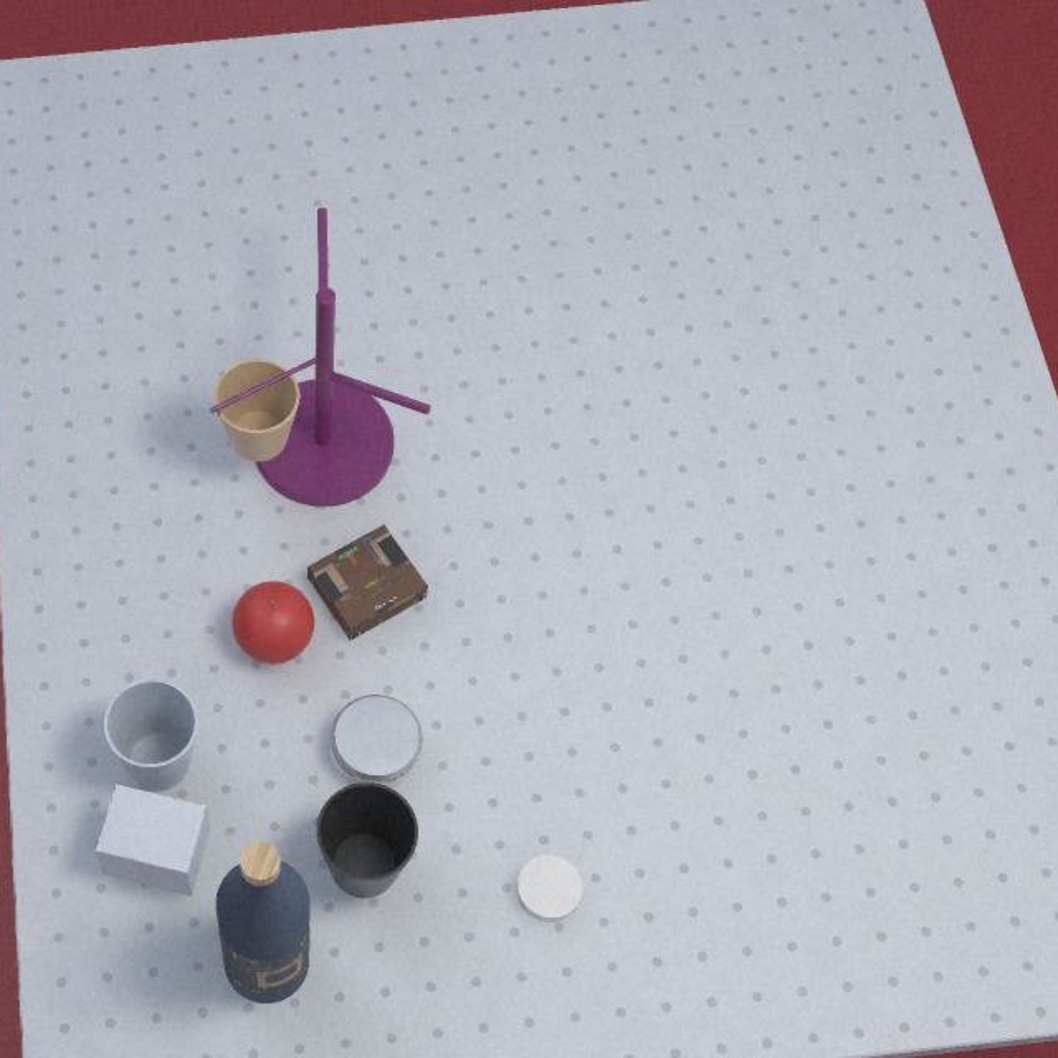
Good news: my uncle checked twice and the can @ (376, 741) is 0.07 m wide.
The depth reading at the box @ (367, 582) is 1.57 m.
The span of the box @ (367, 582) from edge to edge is 0.08 m.
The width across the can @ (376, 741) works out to 0.07 m.
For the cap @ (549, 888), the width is 0.05 m.
